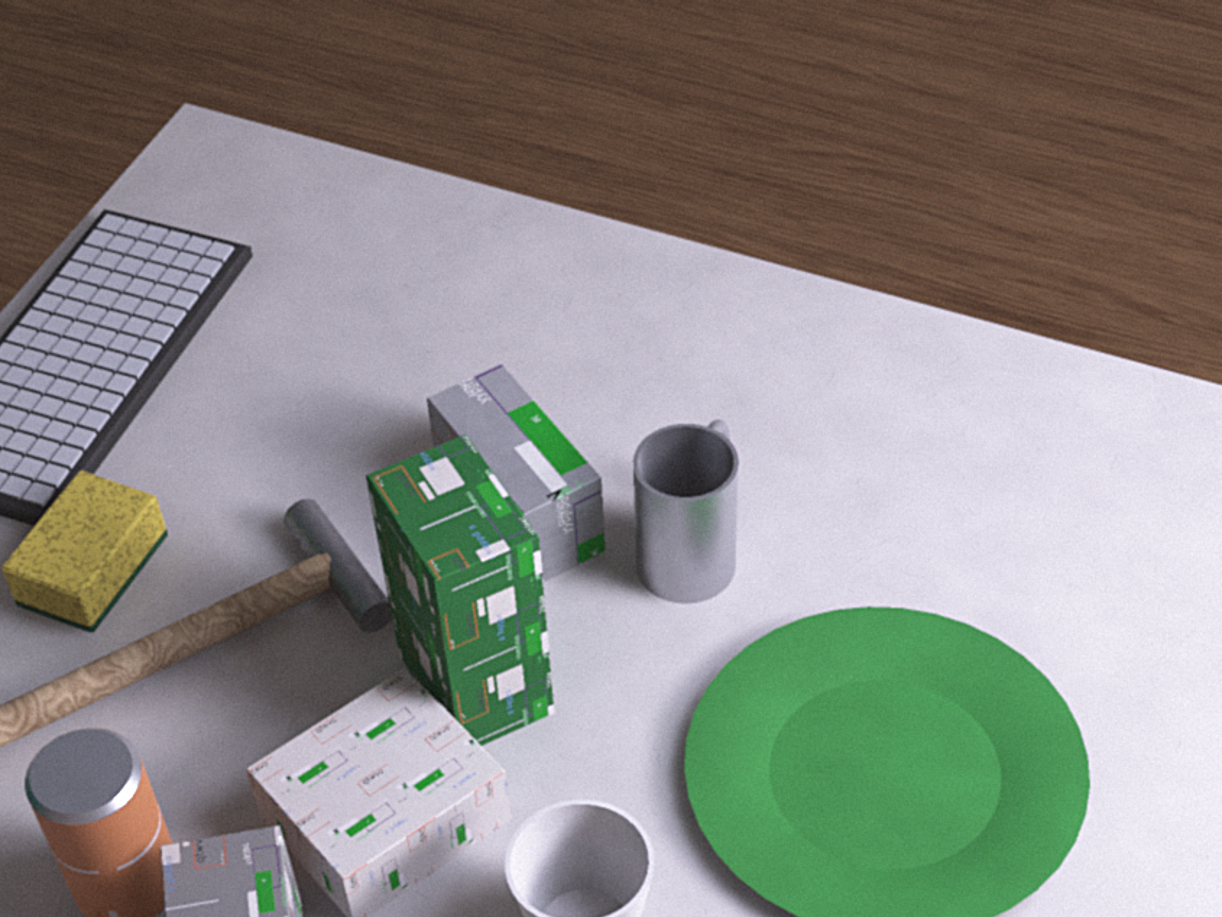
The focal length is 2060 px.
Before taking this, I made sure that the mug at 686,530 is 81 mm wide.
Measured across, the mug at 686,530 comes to 81 mm.
